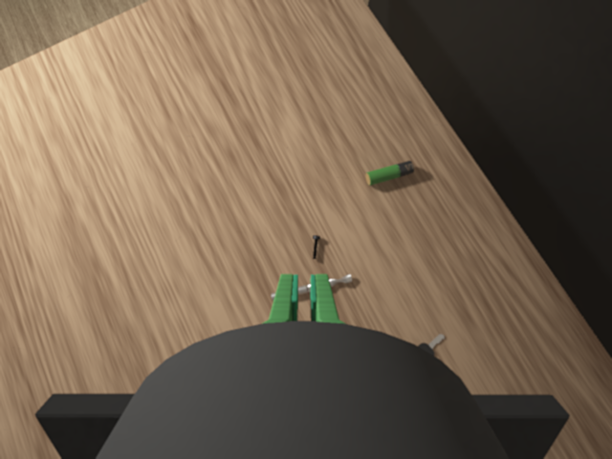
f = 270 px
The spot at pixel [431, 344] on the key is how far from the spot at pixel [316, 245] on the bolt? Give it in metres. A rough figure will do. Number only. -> 0.22
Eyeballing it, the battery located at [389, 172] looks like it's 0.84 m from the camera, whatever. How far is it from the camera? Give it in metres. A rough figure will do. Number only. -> 0.41
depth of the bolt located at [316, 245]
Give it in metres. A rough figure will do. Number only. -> 0.41
